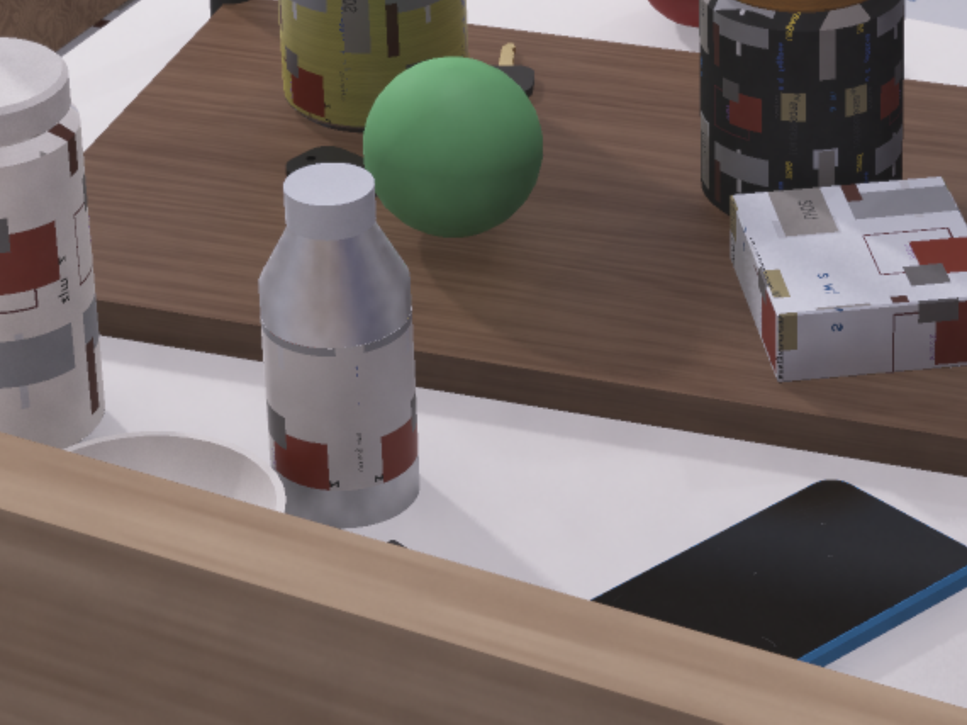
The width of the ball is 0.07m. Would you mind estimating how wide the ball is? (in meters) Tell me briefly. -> From what you told me, 0.07m.
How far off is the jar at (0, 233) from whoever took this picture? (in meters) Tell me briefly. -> It's 1.46m away.
